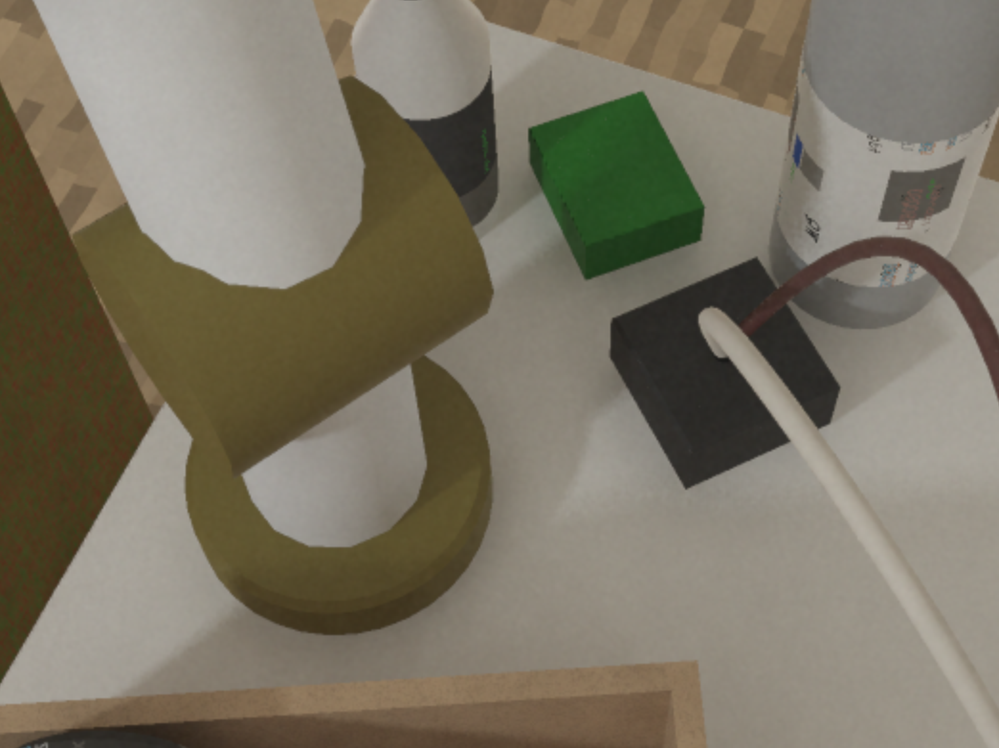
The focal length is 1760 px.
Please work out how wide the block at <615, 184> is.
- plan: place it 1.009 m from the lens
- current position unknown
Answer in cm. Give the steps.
Depth ≈ 87.3 cm
Opposite edges: (553, 213), (676, 155)
Span in the image = √((676 - 553)² + (213 - 155)²) = 136 px
Physical span = depth · span in the image / focal length = 87.3 · 136 / 1760 = 6.7 cm
